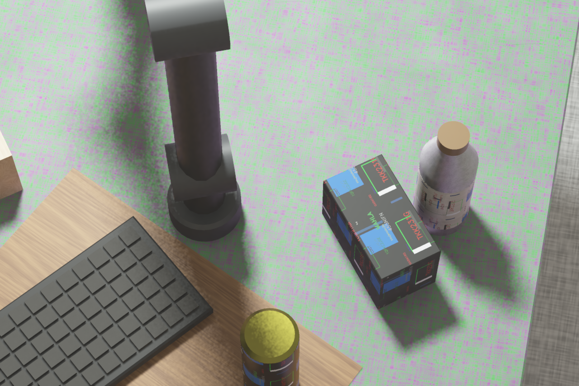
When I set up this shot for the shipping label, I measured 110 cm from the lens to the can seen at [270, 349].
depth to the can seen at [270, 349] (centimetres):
110
